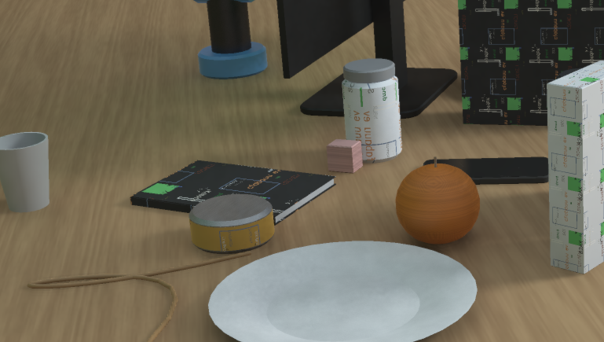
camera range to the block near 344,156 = 1.45m.
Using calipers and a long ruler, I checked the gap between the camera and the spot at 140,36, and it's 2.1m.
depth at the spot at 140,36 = 2.1m.
